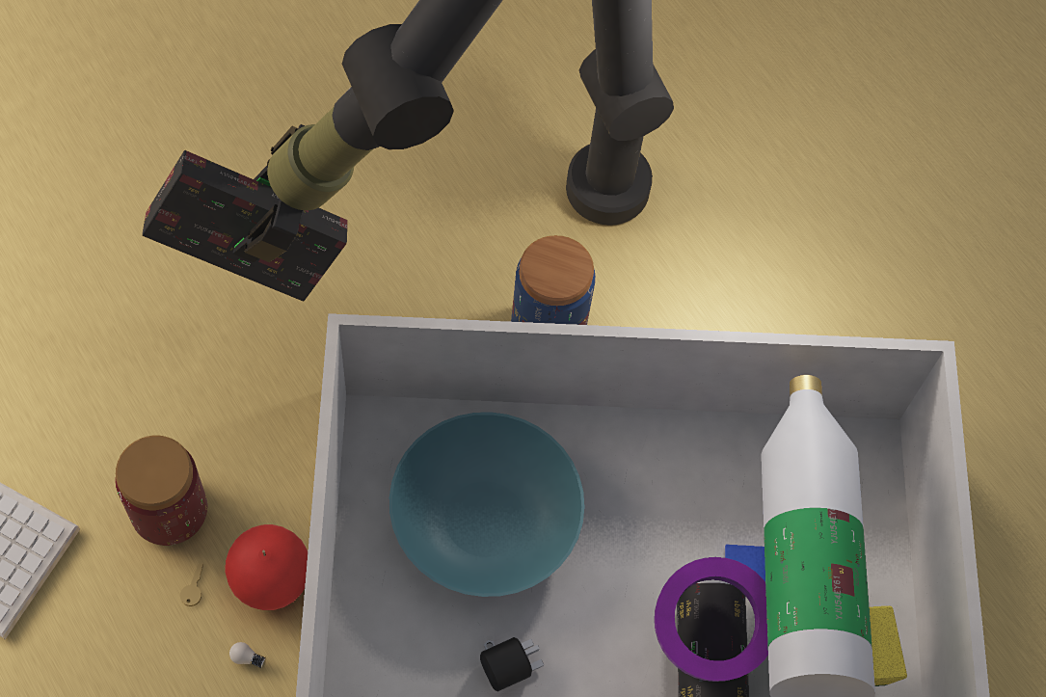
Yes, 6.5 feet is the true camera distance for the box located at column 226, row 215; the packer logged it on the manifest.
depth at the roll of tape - 6.1 feet
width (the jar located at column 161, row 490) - 0.3 feet
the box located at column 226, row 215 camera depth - 6.5 feet
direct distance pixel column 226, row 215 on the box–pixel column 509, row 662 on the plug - 2 feet
